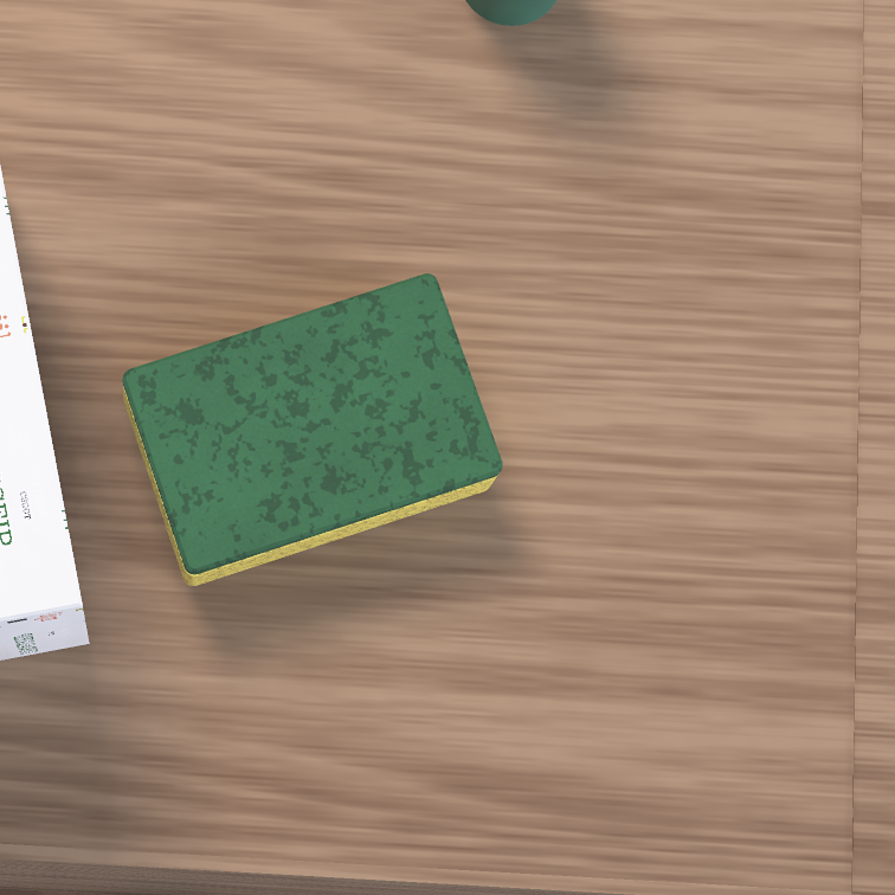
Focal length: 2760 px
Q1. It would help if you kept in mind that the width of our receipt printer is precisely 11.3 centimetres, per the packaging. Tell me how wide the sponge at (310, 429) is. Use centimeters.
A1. 6.1cm

